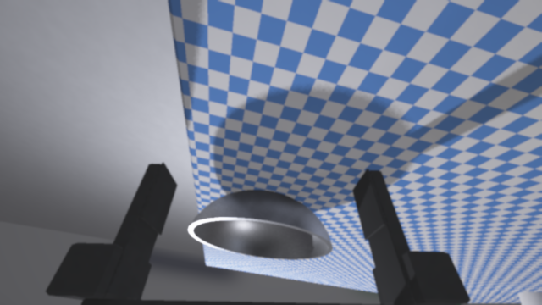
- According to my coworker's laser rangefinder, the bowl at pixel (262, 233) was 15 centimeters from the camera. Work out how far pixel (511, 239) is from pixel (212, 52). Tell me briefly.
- 19.9 centimeters
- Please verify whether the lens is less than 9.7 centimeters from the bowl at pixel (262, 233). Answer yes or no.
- no
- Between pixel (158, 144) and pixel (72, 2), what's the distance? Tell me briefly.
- 54 centimeters
